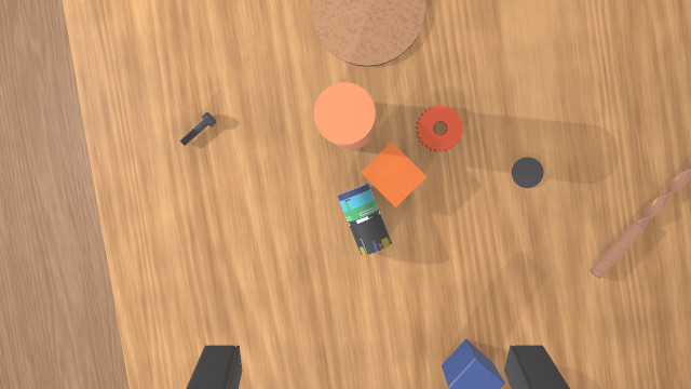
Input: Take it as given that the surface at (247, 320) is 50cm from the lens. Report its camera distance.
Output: 50cm
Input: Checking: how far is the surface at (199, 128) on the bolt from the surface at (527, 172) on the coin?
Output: 32.6cm
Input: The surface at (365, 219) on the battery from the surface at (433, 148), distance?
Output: 9.7cm
